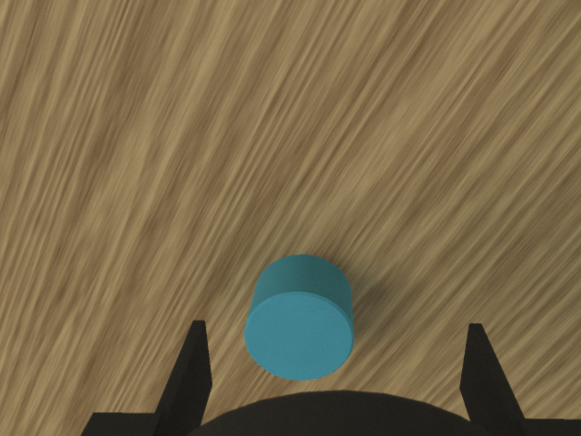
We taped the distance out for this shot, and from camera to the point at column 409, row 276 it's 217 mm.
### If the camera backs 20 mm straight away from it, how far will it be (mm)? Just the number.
237

